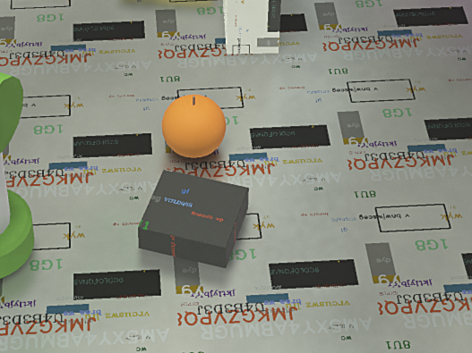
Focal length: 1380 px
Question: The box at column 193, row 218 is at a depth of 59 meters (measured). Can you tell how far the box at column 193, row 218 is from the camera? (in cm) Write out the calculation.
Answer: 59 meters can't be right, so I'll go by the picture.
Physical span ≈ 8.4 cm
Endpoints: (147, 207), (239, 228)
Span in the image = √((239 − 147)² + (228 − 207)²) = 94 px
Distance from the camera = focal length × physical span / span in the image = 1380 × 8.4 / 94 = 123.3 cm
